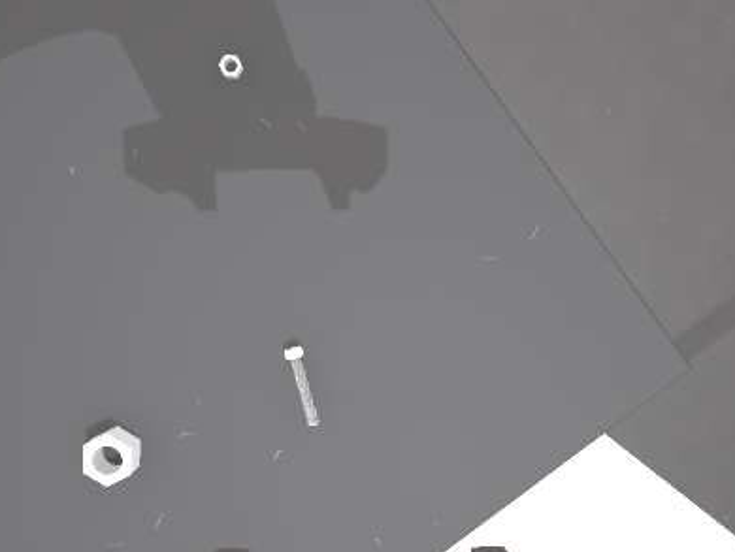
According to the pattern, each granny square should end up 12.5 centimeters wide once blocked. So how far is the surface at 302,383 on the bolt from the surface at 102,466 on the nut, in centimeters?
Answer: 15 centimeters
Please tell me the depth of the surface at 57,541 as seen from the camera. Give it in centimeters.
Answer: 41.1 centimeters
